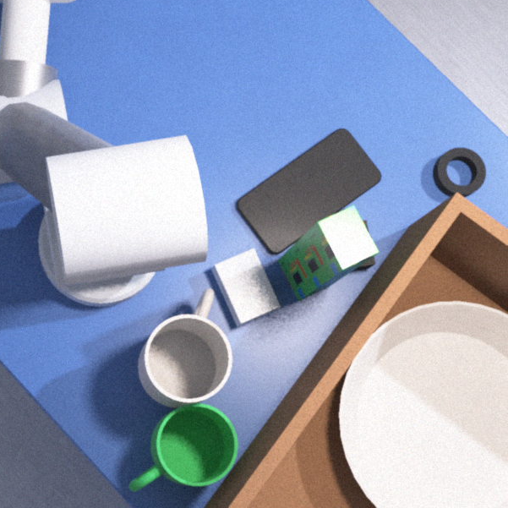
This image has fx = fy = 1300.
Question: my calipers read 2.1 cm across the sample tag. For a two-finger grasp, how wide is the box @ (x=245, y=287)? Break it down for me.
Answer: Distance from the camera ≈ 133.3 cm
Edge pixels: (224, 296), (267, 277)
Size in the image = sqrt((267 - 224)^2 + (296 - 277)^2) = 47 px
Real size = distance from the camera * size in the image / focal length = 133.3 * 47 / 1300 = 4.8 cm
